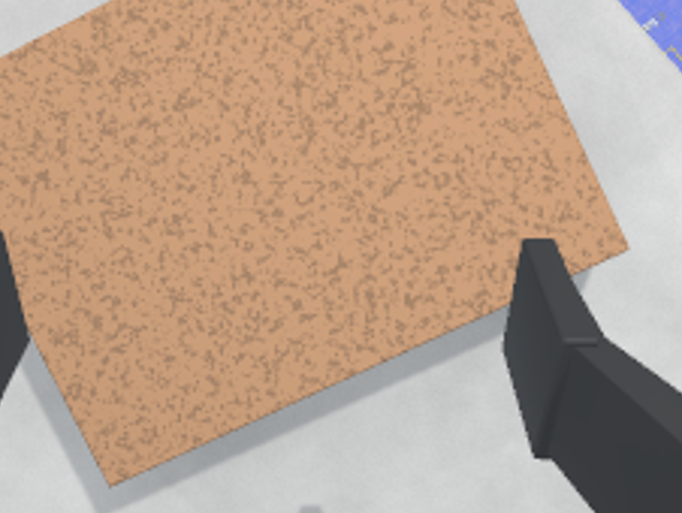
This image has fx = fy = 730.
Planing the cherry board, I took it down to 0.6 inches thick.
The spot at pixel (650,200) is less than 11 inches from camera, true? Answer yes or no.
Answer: yes
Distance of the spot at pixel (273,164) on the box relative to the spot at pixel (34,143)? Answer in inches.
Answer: It comes to 2.7 inches.
